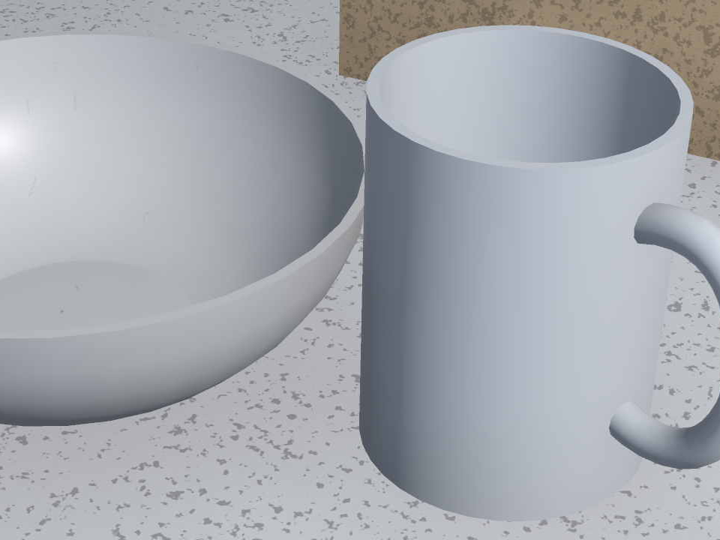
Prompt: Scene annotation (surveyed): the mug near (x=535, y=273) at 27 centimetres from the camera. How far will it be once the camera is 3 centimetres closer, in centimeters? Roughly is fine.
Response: 24 centimetres

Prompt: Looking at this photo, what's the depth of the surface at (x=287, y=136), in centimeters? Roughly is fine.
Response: 36 centimetres

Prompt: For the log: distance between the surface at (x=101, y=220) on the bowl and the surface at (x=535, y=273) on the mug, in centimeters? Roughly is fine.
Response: 14 centimetres

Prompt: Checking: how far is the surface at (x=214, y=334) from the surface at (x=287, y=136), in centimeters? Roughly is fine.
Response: 9 centimetres

